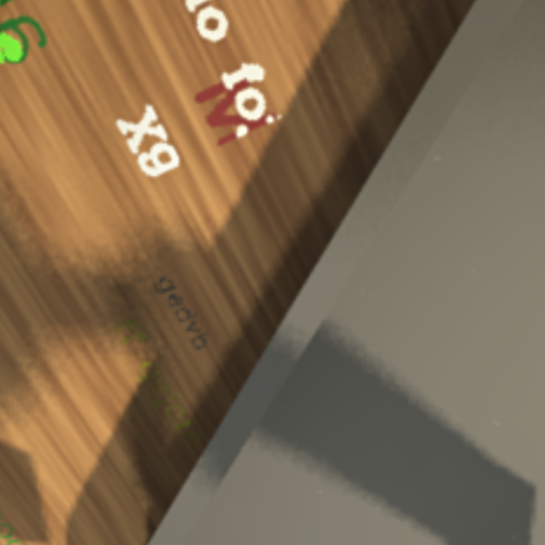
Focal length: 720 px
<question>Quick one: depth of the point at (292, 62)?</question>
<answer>roughly 12.7 cm</answer>
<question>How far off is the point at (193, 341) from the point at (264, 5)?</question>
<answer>roughly 6.1 cm</answer>
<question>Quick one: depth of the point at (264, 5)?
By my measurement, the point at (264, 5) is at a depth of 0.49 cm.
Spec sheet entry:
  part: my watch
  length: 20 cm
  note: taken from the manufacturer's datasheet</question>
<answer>I think there's been a mix-up: it looks like 12.6 cm, not 0.49 cm.</answer>
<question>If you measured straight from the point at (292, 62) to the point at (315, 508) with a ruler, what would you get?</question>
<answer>roughly 8.6 cm</answer>
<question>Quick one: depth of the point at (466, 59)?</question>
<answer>roughly 10 cm</answer>
